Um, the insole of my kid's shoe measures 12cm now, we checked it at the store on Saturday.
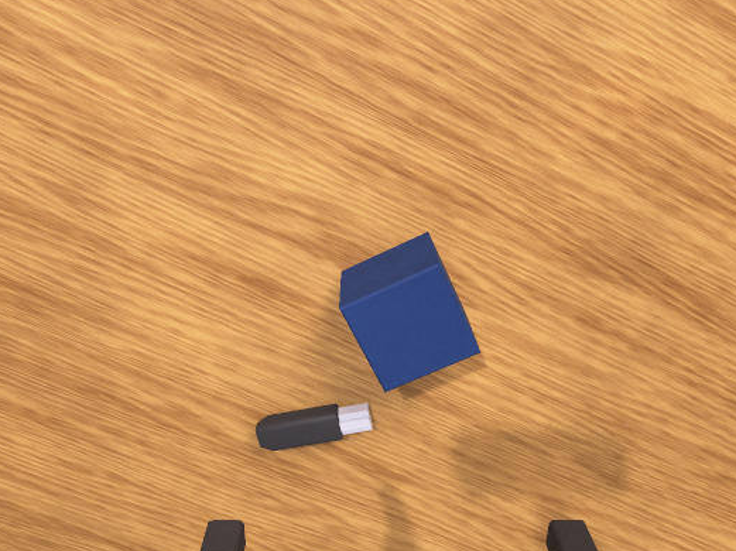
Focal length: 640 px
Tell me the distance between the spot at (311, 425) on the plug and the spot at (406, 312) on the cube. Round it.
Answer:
9cm.
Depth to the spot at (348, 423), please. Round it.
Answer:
31cm.
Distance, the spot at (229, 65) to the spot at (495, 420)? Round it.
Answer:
21cm.
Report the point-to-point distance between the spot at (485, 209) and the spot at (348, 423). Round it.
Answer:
12cm.
